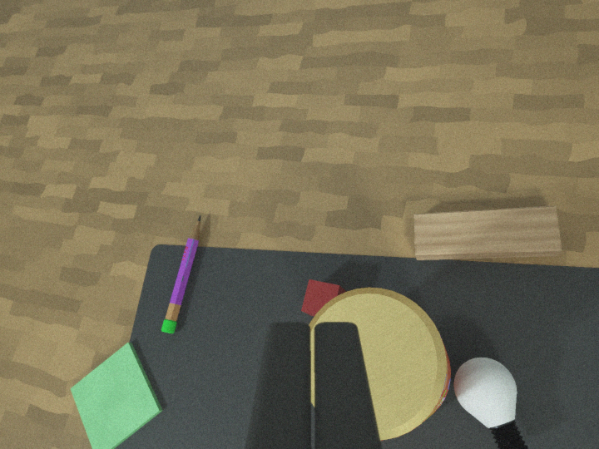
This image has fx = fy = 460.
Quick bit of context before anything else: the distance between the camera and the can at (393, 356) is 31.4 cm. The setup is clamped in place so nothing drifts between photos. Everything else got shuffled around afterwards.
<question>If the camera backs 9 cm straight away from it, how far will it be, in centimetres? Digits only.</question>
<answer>40.4</answer>
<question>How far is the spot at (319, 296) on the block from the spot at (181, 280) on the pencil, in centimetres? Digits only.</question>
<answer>17.9</answer>
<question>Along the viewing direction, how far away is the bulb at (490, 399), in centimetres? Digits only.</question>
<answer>37.8</answer>
